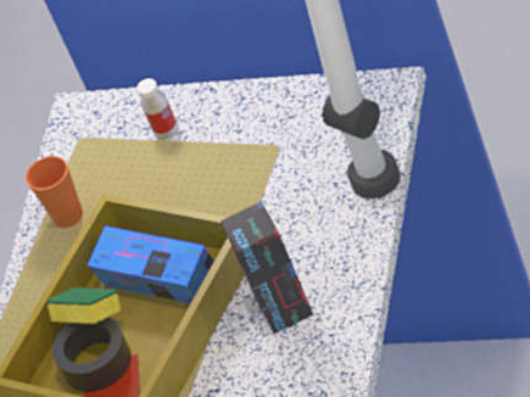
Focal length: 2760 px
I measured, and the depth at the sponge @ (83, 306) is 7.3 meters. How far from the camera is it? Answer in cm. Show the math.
Distance ≈ 730.0 cm (as stated)
No estimate is needed, so the answer is 730.0 cm.
